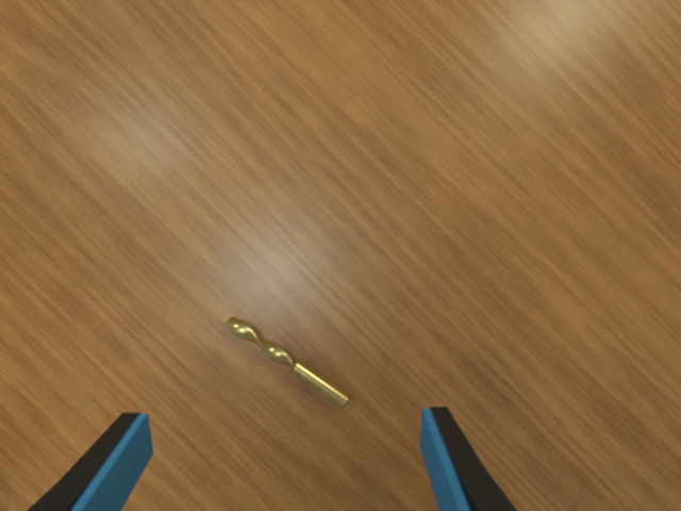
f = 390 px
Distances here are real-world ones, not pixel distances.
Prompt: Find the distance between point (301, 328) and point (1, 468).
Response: ~0.152 m.

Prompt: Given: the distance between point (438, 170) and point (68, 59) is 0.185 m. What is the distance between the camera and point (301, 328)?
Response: ~0.186 m.

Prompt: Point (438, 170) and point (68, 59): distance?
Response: 0.185 m.

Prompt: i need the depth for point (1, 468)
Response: ~0.18 m.

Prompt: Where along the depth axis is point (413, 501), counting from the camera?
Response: ~0.185 m.

